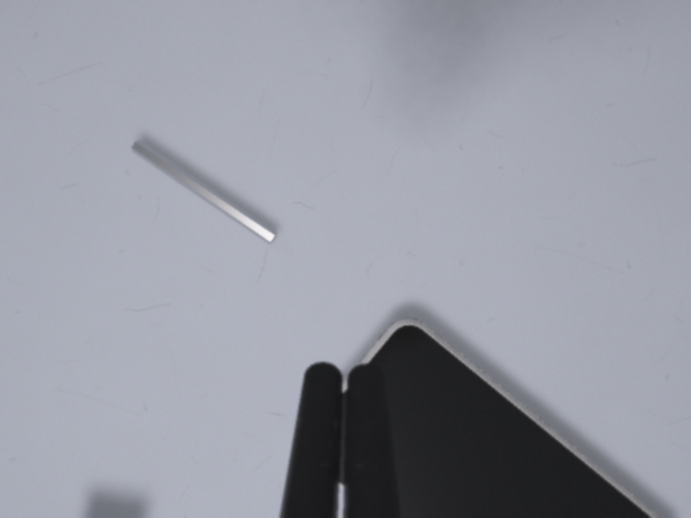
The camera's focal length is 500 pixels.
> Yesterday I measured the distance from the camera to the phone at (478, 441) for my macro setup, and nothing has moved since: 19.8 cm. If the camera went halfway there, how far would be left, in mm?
99
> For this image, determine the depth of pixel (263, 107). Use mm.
203
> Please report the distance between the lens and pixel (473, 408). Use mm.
198
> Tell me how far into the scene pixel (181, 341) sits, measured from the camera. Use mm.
206
